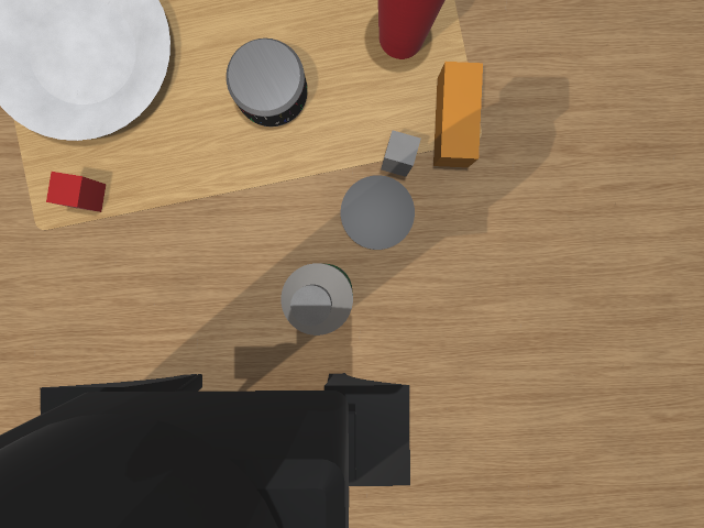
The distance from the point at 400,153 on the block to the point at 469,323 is 0.211 m.
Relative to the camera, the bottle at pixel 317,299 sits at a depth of 0.237 m.
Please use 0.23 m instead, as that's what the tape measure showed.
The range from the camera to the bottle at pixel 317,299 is 0.23 m.
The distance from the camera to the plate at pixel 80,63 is 0.362 m.
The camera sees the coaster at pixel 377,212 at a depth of 0.365 m.
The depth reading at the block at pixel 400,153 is 0.326 m.
